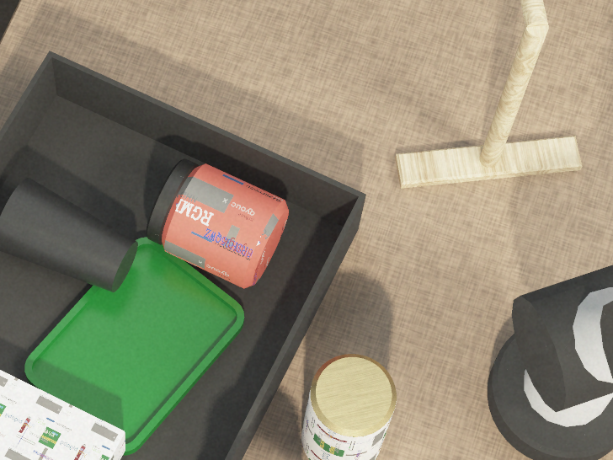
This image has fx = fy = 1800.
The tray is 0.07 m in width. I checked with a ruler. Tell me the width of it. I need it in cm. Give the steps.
Actual size = 7.0 cm (your figure)
There's nothing to calculate: the width is 7.0 cm.
